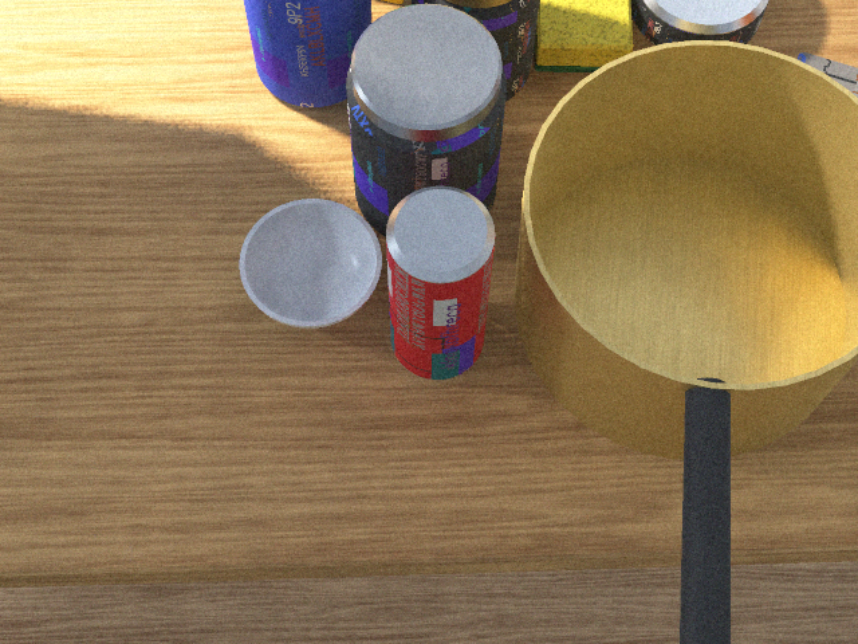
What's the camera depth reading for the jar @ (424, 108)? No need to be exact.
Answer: 0.68 m
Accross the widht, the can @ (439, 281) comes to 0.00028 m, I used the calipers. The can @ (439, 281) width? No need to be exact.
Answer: I think there's been a mix-up: it looks like 0.05 m, not 0.00028 m.
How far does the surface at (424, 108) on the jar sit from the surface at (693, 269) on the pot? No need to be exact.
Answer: 0.2 m
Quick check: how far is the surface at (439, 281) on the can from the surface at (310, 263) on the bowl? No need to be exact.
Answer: 0.16 m
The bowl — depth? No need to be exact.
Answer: 0.79 m
